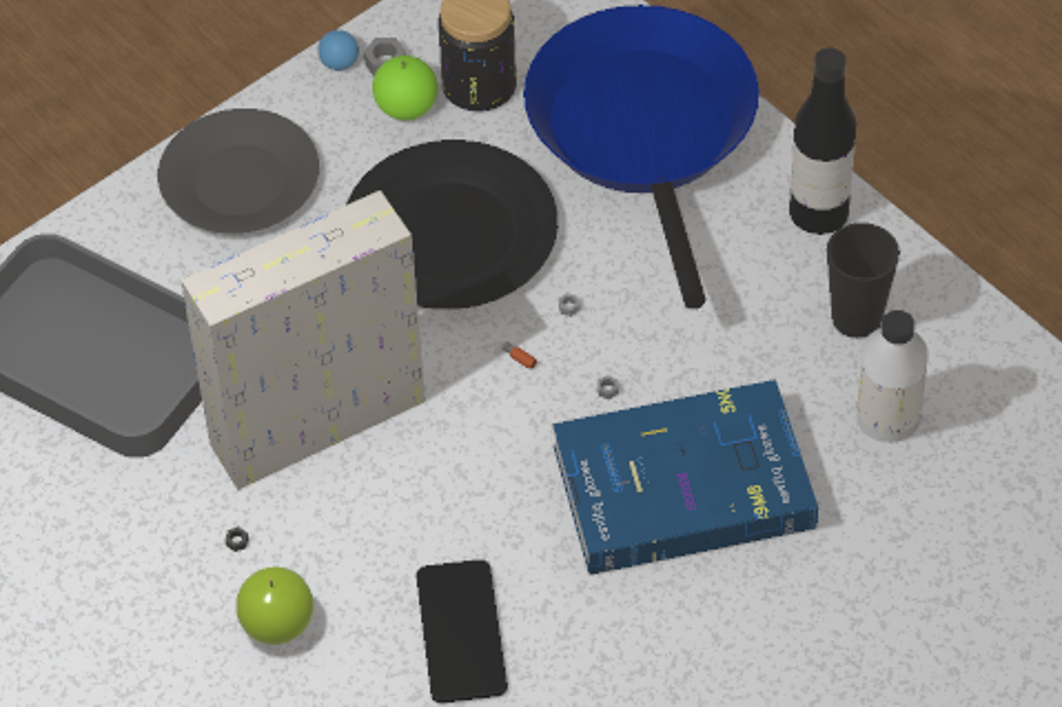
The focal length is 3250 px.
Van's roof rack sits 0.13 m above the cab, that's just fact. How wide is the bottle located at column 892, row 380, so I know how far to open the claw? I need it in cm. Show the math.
Depth ≈ 301.3 cm
Endpoints: (862, 372), (923, 380)
Span in pixels = √((923 - 862)² + (380 - 372)²) = 62 px
Actual span = depth · span in pixels / focal length = 301.3 · 62 / 3250 = 5.7 cm
